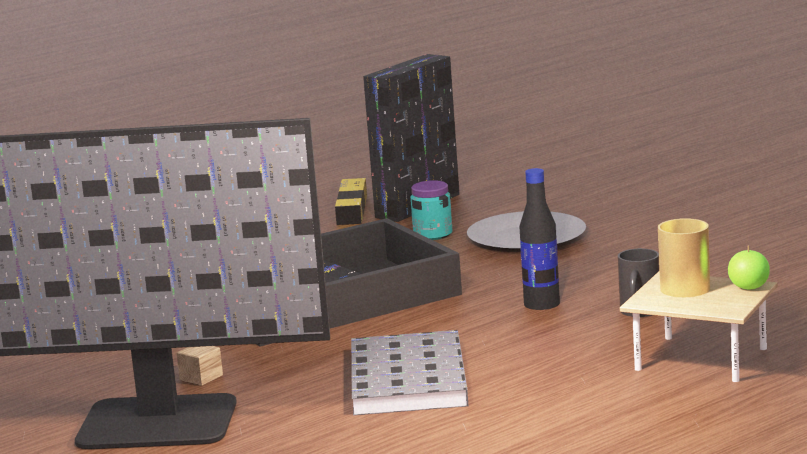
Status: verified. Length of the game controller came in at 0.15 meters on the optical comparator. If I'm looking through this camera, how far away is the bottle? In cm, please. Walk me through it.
True size ≈ 23.9 cm
Edge pixels: (534, 168), (542, 309)
Size in pixels = sqrt((542 - 534)^2 + (309 - 168)^2) = 141 px
Focal length ≈ 1920 px
Distance from the camera = focal length * true size / size in pixels = 1920 * 23.9 / 141 = 325.4 cm
